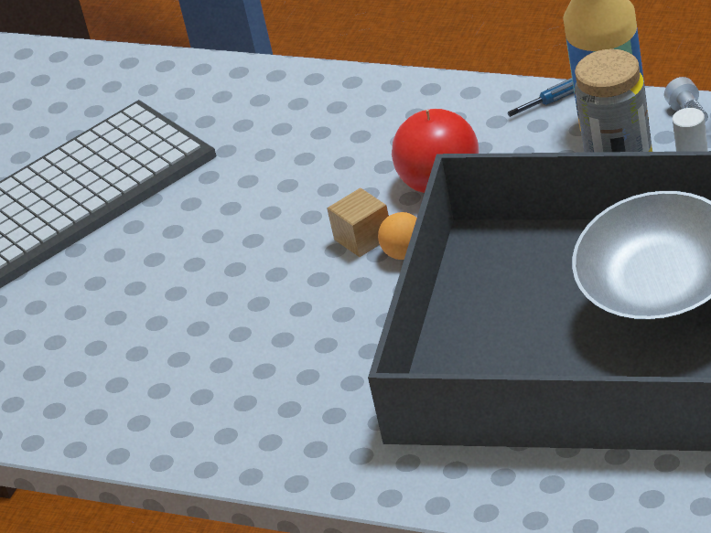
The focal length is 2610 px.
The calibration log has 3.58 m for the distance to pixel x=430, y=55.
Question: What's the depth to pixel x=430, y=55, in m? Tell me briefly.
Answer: You said it's 3.58 m.

